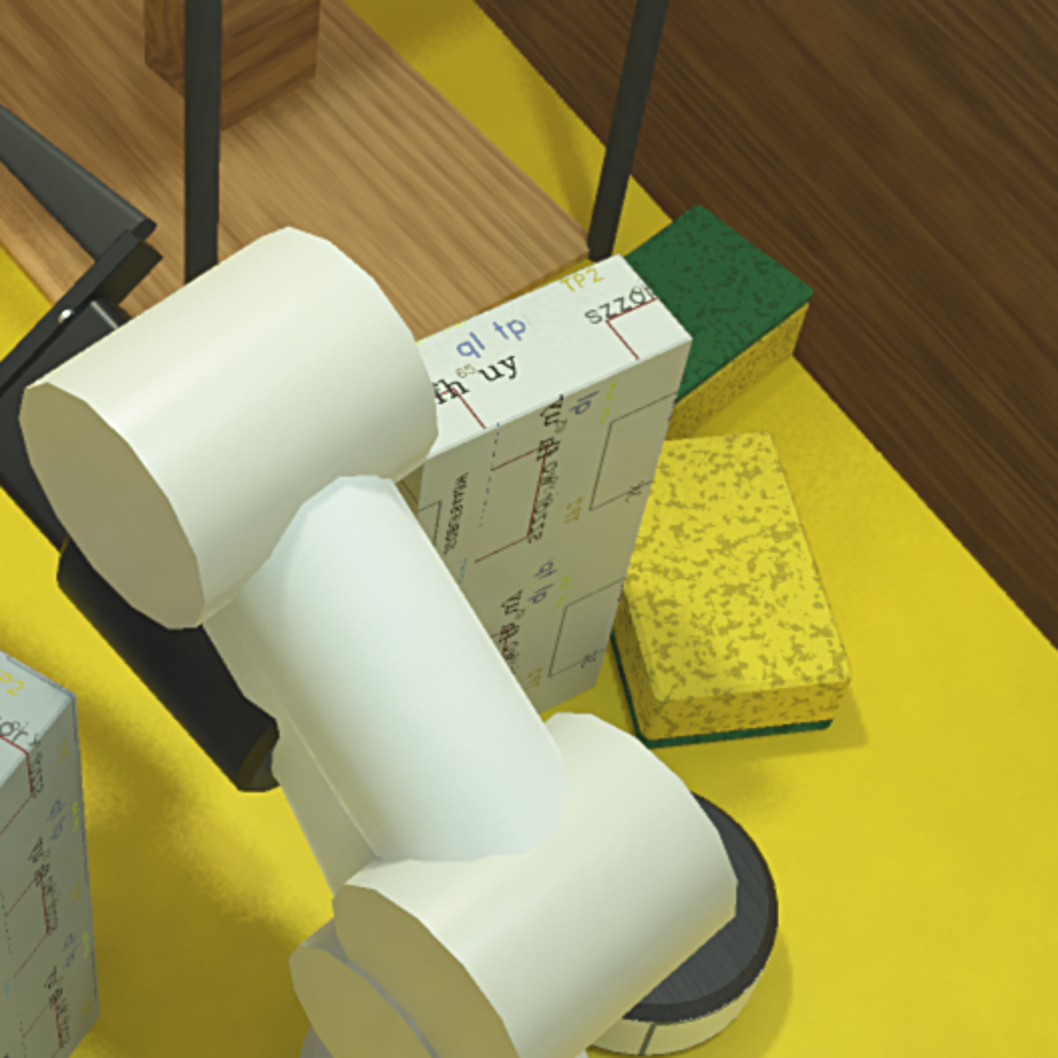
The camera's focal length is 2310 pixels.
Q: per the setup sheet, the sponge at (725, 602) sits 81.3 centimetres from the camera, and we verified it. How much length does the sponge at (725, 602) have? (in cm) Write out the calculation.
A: Distance from the camera = 81.3 cm (as stated)
Opposite edges: (706, 438), (740, 737)
Span in the image = sqrt((740 - 706)^2 + (737 - 438)^2) = 301 px
Physical span = distance from the camera * span in the image / focal length = 81.3 * 301 / 2310 = 10.6 cm
